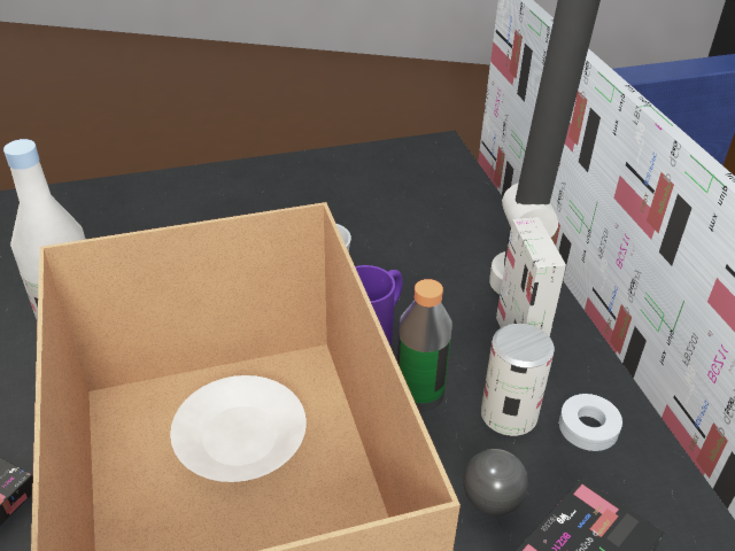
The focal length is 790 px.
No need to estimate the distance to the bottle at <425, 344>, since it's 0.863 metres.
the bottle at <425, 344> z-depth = 0.863 metres
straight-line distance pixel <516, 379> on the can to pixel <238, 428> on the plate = 0.316 metres
